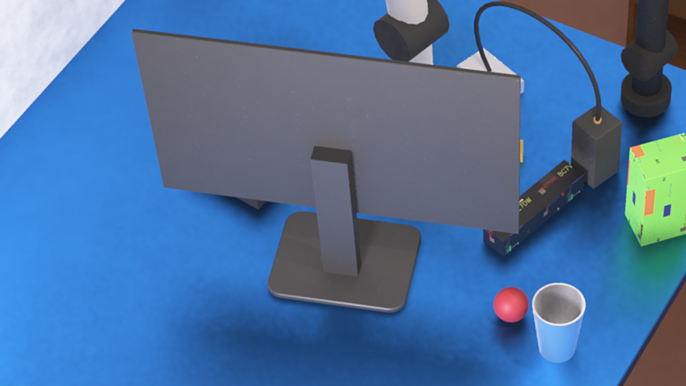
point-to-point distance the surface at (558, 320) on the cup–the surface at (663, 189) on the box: 26 cm
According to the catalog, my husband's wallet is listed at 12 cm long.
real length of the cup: 12 cm
